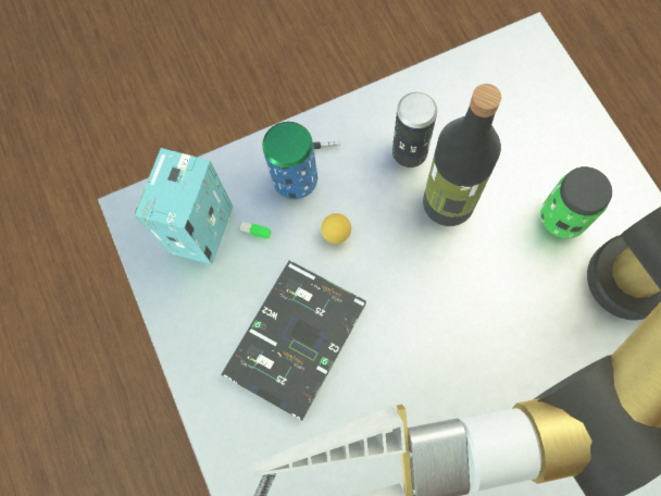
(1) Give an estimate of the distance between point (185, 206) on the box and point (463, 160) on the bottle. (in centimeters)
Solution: 33.3 cm
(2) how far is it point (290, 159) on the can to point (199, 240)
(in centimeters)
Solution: 15.7 cm
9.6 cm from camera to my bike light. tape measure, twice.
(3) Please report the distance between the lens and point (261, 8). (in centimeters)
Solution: 199.5 cm
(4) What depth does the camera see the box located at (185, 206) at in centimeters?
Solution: 80.4 cm
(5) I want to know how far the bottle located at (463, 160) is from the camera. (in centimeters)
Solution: 75.9 cm
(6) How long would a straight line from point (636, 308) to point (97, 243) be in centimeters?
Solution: 138.2 cm
